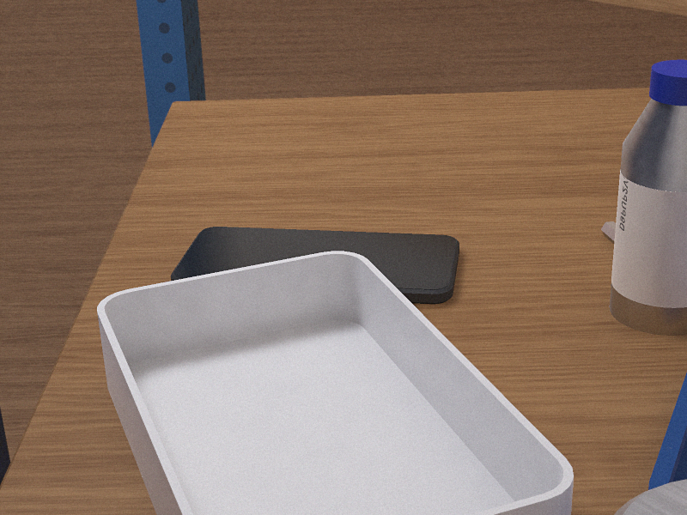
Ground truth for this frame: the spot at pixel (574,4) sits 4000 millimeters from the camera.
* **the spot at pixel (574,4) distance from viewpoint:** 4000 millimeters
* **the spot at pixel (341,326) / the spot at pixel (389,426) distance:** 90 millimeters
